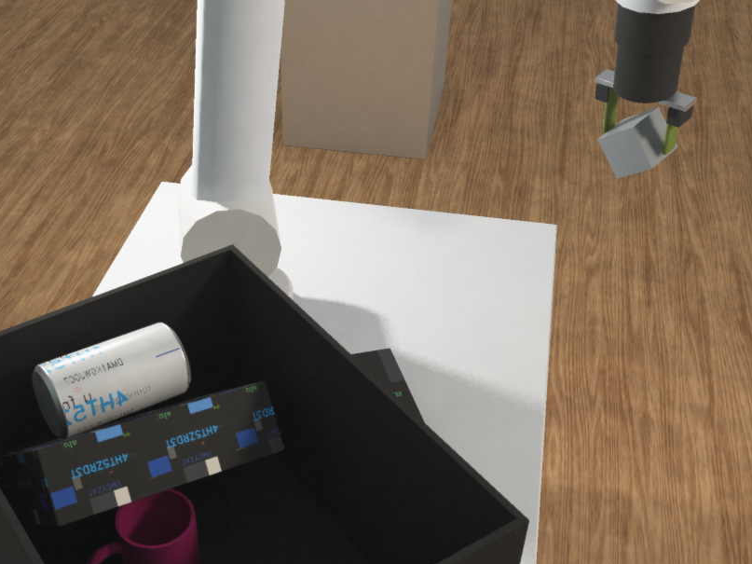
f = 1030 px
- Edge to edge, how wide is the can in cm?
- Approx. 6.4 centimetres
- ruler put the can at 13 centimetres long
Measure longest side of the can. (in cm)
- 13 centimetres
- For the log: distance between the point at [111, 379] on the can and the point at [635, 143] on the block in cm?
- Approx. 63.4 centimetres
